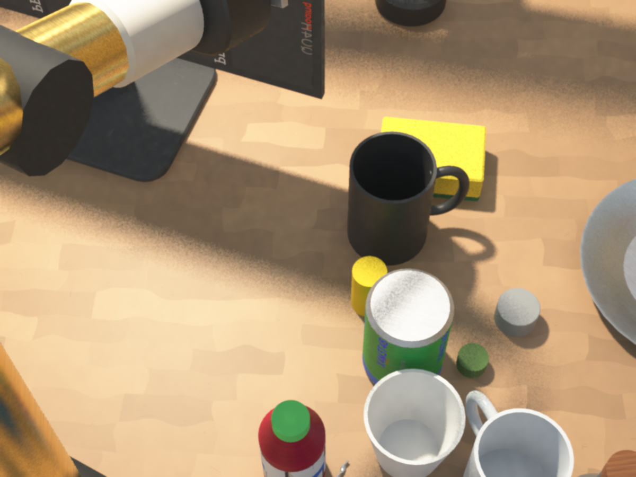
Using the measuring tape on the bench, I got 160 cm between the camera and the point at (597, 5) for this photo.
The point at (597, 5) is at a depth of 160 cm.
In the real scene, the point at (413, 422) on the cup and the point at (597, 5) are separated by 72.8 cm, point to point.
